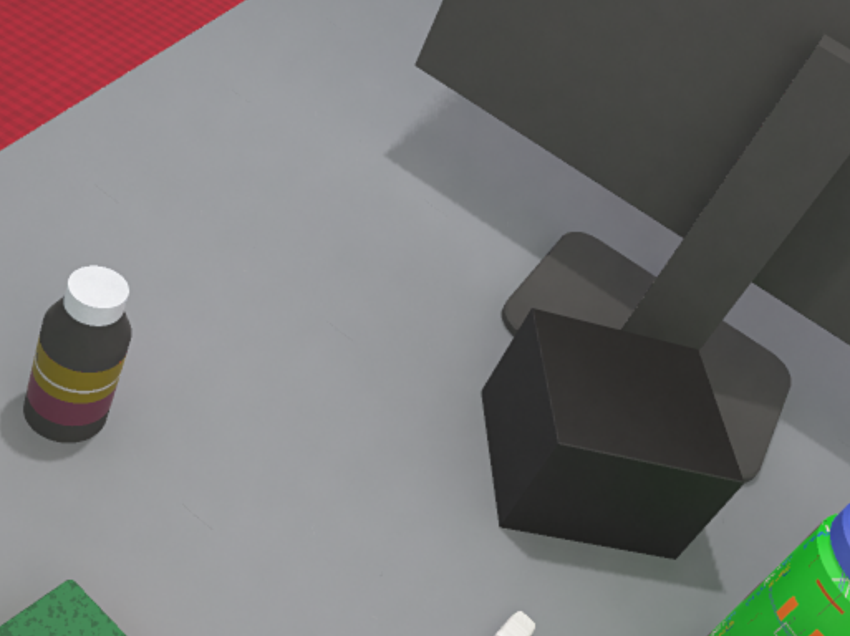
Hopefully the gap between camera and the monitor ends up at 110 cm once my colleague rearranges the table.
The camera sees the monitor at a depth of 74.4 cm.
